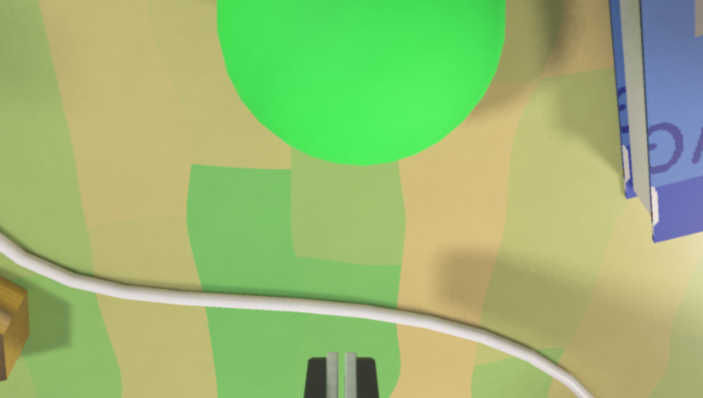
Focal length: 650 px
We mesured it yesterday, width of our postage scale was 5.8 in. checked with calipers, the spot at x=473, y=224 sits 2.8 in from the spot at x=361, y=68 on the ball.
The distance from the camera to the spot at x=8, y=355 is 5.5 in.
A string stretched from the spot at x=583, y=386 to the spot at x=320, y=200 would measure 3.6 in.
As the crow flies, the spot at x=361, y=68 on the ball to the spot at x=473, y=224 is 2.8 in.
